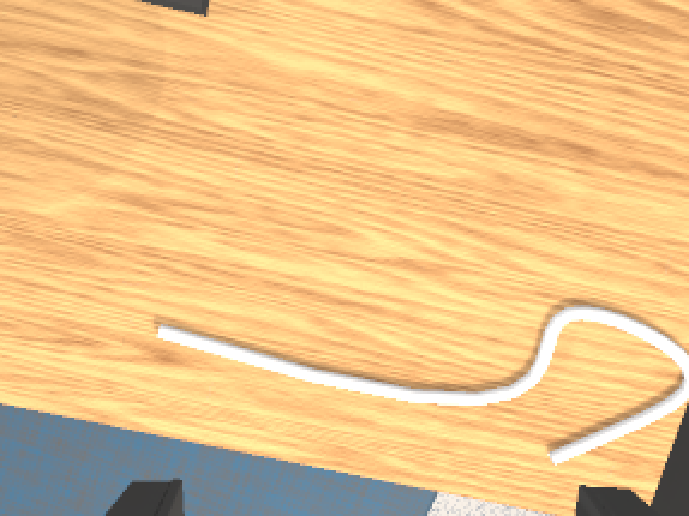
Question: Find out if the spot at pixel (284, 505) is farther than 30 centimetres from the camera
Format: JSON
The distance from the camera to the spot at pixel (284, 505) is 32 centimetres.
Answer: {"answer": true}

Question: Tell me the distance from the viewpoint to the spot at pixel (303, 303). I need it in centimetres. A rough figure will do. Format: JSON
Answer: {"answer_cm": 31}

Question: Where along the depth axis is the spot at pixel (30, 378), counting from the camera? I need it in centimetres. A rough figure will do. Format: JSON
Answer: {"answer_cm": 31}

